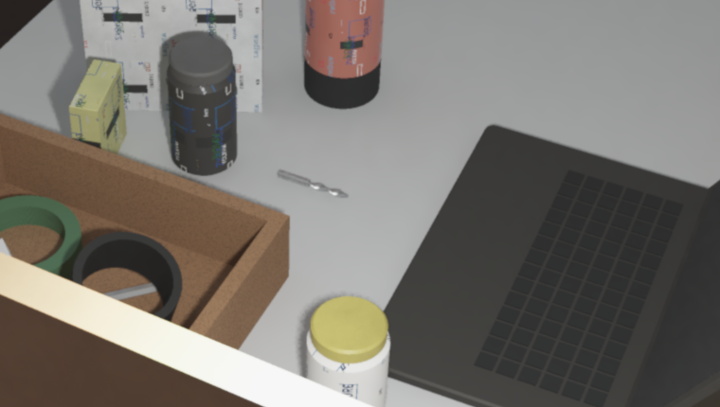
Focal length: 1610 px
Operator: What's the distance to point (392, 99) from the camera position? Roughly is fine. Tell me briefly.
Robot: Roughly 160 cm from the viewpoint.
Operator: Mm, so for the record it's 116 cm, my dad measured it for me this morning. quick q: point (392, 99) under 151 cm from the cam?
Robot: yes
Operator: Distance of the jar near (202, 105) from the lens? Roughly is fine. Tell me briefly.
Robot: 105 cm from the camera.
